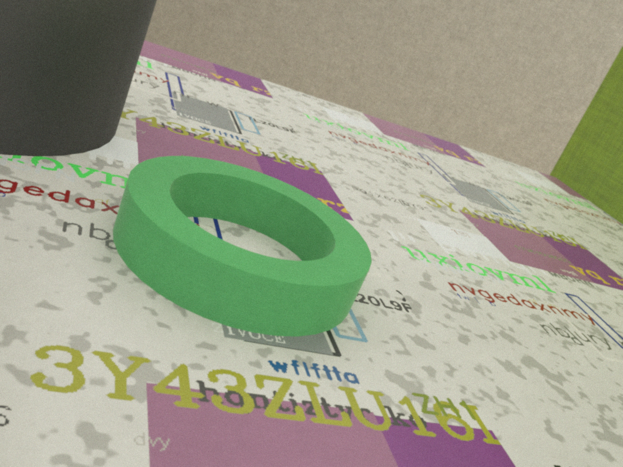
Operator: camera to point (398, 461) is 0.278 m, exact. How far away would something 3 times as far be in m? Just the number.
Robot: 0.834
